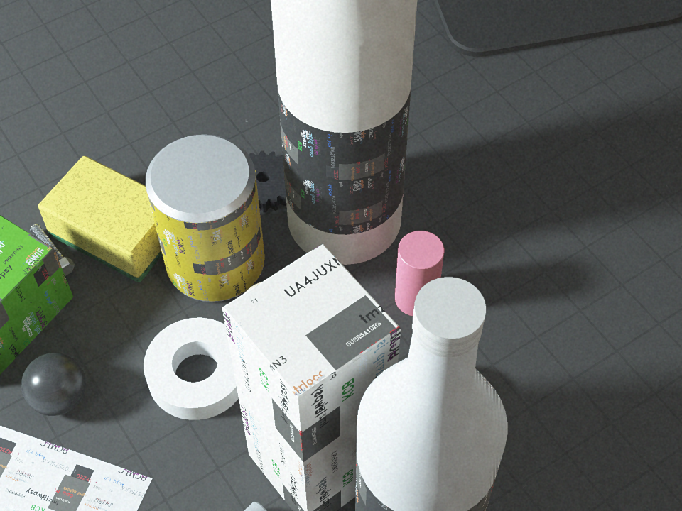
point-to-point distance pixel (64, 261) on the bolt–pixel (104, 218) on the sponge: 47 millimetres
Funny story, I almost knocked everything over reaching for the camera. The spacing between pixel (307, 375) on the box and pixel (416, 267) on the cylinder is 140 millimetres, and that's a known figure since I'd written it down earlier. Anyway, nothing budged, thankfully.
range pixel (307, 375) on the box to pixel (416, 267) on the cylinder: 140 millimetres
